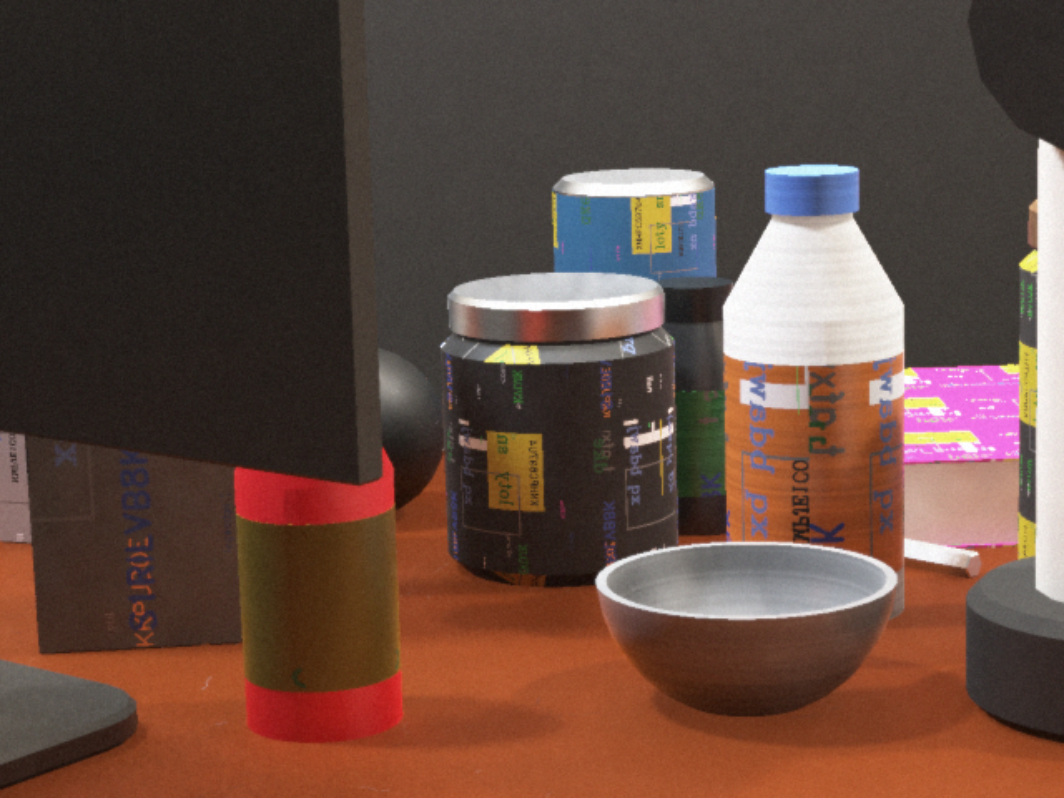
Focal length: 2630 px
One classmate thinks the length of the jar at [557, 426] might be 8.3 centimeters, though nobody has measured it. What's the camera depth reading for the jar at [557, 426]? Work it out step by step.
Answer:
Physical size ~ 11.6 cm
Edge pixels: (556, 273), (562, 585)
Size in the image = sqrt((562 - 556)**2 + (585 - 273)**2) = 312 px
Distance from the camera = focal length * physical size / size in the image = 2630 * 11.6 / 312 = 97.8 cm
